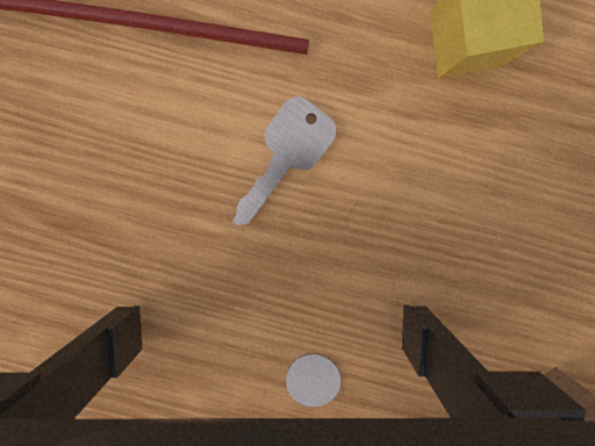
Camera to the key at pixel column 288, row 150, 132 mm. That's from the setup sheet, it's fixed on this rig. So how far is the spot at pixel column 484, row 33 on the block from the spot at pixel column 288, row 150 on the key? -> Straight line: 71 mm.
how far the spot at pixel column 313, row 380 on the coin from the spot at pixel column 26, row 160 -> Straight line: 140 mm.
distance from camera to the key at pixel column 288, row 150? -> 132 mm from the camera.
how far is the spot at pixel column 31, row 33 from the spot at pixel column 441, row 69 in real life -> I get 149 mm.
